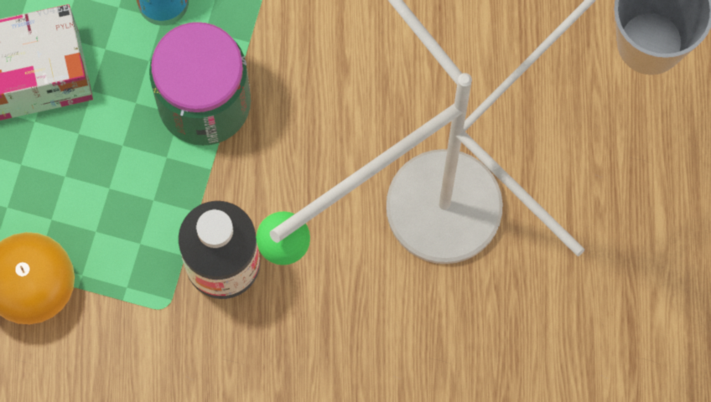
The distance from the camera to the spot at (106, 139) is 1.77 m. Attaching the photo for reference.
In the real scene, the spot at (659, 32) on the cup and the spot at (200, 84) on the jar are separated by 0.32 m, point to point.
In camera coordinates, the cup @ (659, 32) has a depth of 1.63 m.
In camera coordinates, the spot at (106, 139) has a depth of 1.77 m.
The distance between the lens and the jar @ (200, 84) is 1.68 m.
